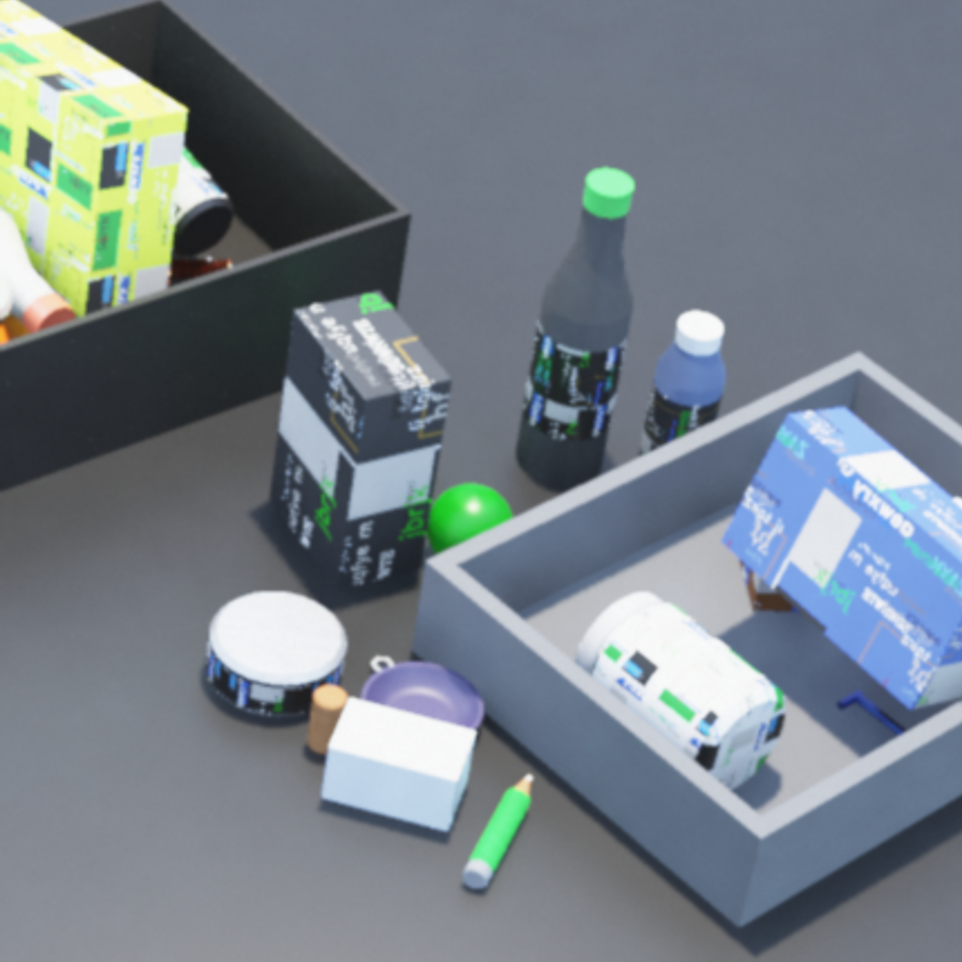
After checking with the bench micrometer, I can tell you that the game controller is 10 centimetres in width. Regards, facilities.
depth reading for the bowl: 253 centimetres
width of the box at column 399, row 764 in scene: 8 centimetres
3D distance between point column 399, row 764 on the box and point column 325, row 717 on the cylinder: 7 centimetres
